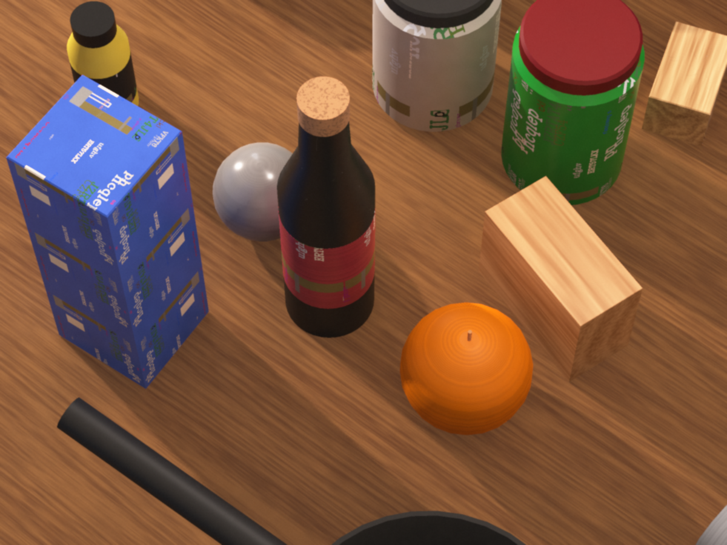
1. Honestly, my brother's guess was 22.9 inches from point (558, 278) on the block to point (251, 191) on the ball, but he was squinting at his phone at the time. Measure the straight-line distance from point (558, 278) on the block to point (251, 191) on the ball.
Roughly 8.3 inches.
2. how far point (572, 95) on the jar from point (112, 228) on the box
Roughly 12.4 inches.
